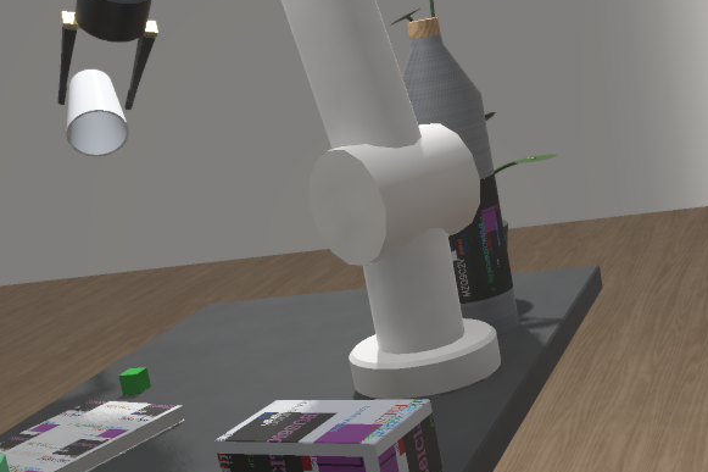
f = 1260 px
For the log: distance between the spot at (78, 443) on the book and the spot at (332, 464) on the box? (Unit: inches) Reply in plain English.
The Euclidean distance from the spot at (78, 443) on the book to the spot at (332, 464) on the box measures 13.6in.

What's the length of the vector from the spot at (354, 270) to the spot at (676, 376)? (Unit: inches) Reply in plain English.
Measured point to point, the spot at (354, 270) and the spot at (676, 376) are 91.3in apart.

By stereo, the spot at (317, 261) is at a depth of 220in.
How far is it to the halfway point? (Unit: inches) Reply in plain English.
That would be 110in.

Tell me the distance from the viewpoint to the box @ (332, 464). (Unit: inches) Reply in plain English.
The distance from the camera to the box @ (332, 464) is 31.5in.

